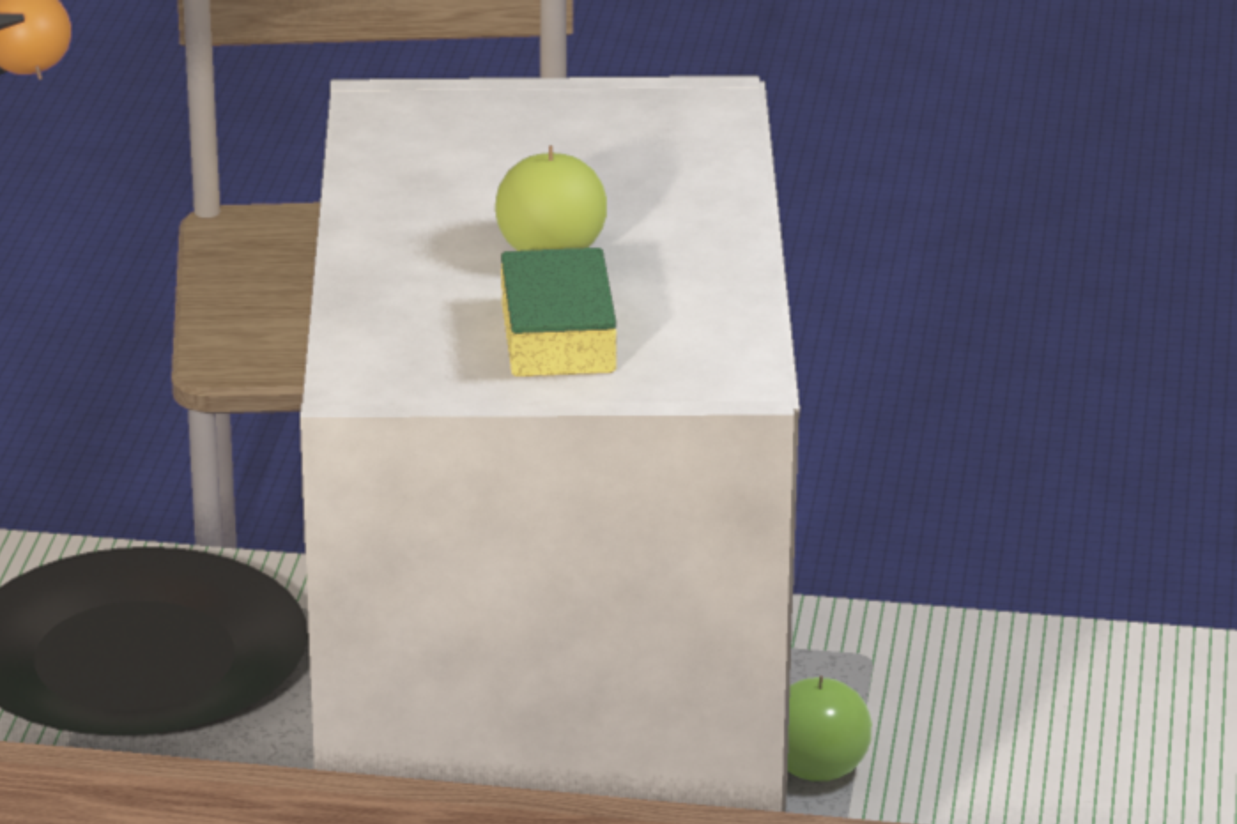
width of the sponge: 0.07 metres
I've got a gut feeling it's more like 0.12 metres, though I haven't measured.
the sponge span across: 0.07 metres
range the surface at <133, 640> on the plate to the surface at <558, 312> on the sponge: 0.66 metres
